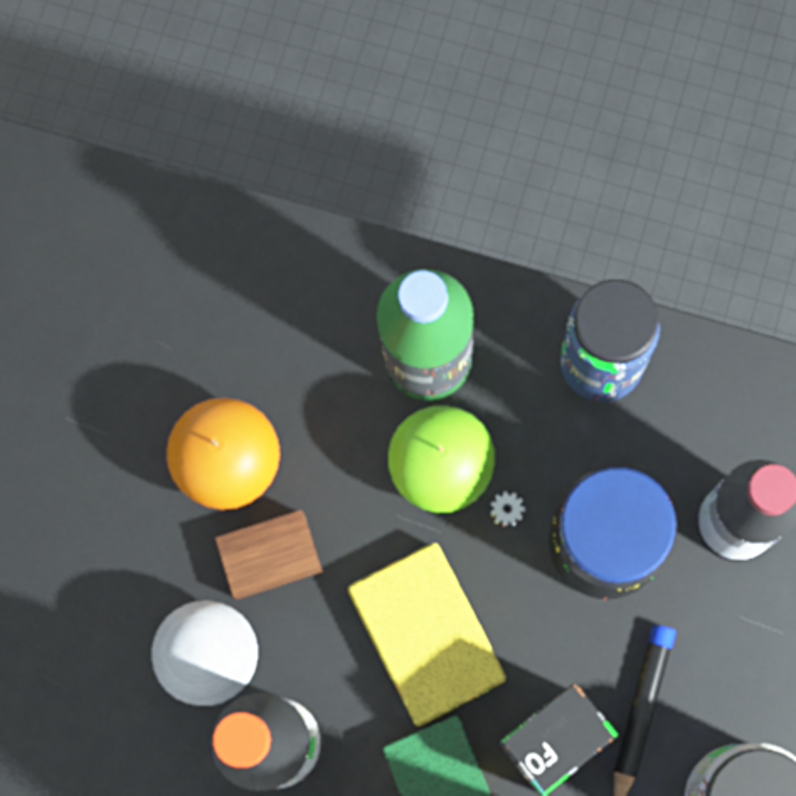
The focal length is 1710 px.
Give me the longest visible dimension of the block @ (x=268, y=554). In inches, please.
2.5
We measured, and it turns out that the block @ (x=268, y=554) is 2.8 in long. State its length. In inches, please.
2.8
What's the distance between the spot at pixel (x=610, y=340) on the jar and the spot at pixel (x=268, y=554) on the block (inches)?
12.9
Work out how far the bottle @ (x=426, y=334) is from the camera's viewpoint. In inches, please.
49.7
